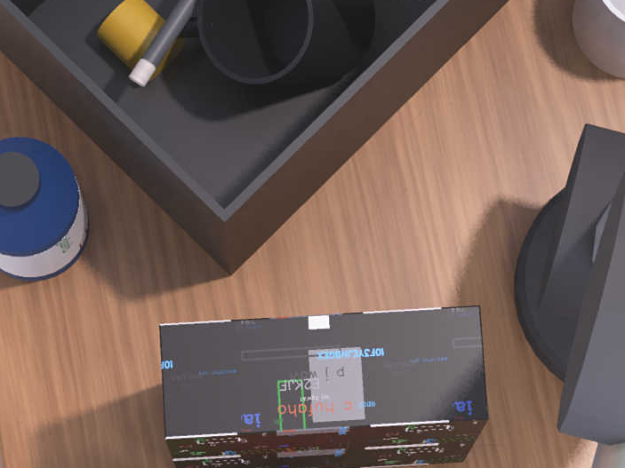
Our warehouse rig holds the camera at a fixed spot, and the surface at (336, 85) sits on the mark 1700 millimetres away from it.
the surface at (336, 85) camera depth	1700 millimetres
